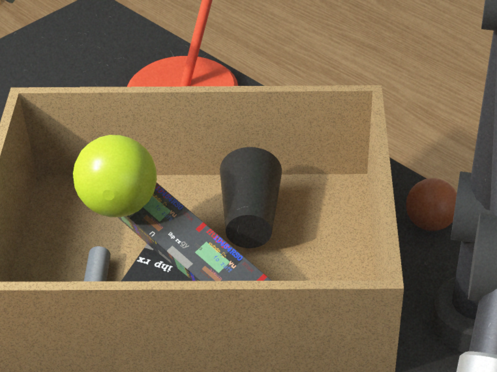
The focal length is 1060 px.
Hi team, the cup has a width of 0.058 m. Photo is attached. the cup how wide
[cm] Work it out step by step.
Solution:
Real size = 5.8 cm (from the question)
Answer: 5.8 cm
